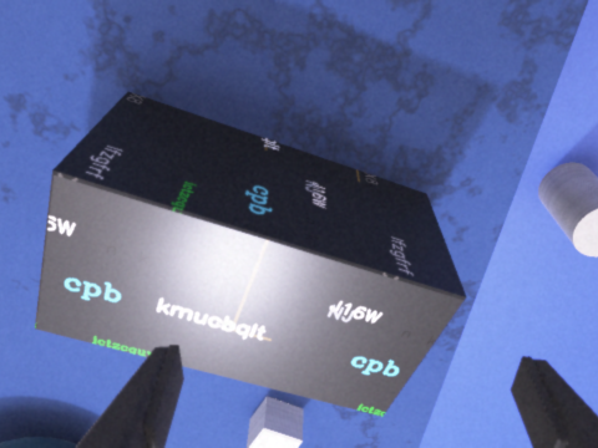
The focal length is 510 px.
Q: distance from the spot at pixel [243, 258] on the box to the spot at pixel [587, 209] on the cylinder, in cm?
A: 12.7 cm.
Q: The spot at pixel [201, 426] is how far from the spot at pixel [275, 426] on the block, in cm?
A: 5.6 cm.
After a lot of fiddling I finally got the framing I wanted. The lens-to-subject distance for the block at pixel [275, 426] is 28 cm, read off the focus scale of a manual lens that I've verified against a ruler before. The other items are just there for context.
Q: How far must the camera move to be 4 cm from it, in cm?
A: 24 cm.
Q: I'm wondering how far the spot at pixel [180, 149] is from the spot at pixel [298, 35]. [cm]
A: 6.1 cm.
